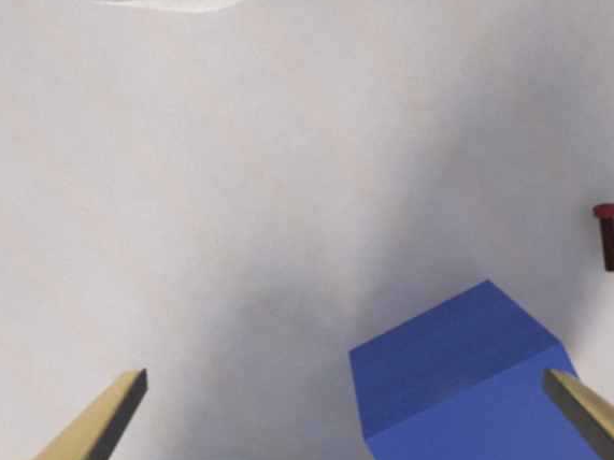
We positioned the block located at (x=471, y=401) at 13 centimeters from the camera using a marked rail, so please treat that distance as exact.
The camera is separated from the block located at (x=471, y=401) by 13 centimeters.
